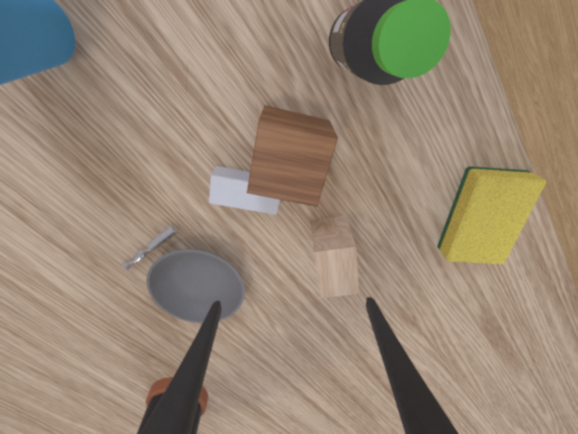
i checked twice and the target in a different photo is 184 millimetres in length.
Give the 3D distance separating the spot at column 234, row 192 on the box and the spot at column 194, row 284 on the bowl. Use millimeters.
Around 144 millimetres, point to point.
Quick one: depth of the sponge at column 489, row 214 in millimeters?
Depth: 293 millimetres.
